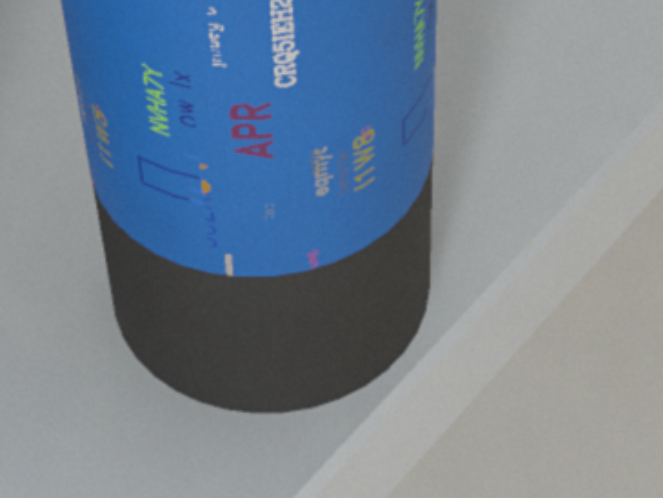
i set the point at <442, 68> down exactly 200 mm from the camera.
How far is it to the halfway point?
100 mm.
